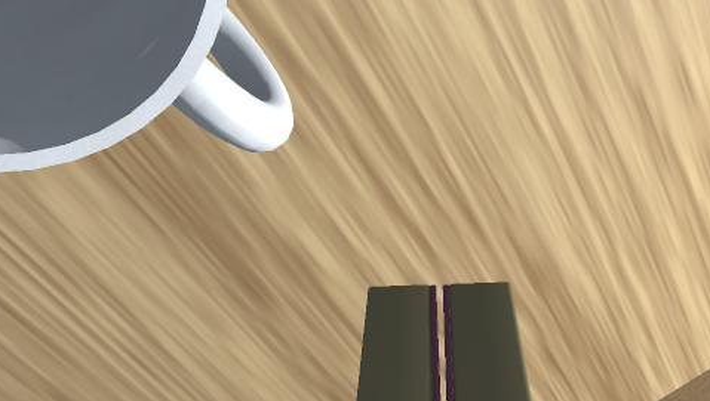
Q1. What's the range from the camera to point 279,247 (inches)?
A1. 11.2 inches

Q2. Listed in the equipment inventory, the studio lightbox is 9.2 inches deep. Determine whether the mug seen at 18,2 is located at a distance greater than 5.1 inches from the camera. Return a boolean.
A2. true

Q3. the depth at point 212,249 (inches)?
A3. 10.9 inches

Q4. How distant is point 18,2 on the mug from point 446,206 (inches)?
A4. 5.9 inches

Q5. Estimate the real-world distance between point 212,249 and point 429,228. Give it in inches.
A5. 2.8 inches

